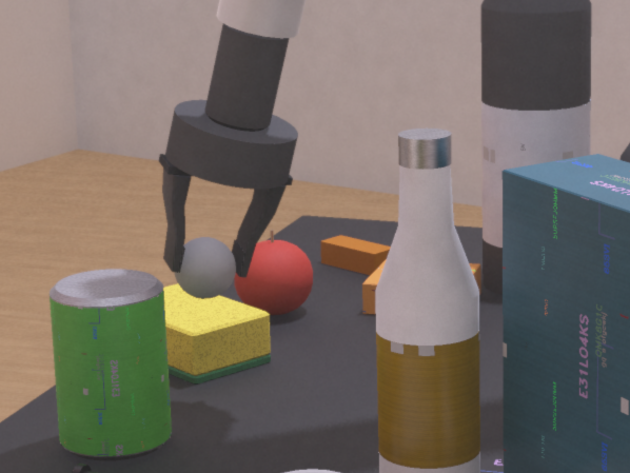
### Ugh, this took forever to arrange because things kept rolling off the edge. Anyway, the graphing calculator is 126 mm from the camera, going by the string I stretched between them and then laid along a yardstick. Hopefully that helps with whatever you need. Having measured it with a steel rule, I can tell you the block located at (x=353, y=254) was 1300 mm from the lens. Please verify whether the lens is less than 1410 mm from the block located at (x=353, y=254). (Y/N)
Y.

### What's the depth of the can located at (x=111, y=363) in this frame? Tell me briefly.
The distance between the lens and the can located at (x=111, y=363) is 965 mm.

